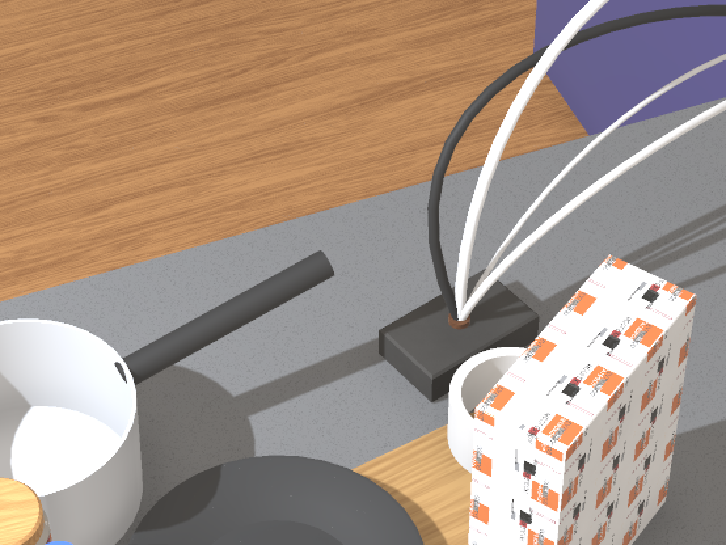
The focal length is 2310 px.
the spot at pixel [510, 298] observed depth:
1.8 meters
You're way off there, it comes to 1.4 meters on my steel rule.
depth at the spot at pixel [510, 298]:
1.4 meters
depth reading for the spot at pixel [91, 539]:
1.3 meters
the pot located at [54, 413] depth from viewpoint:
1.4 meters
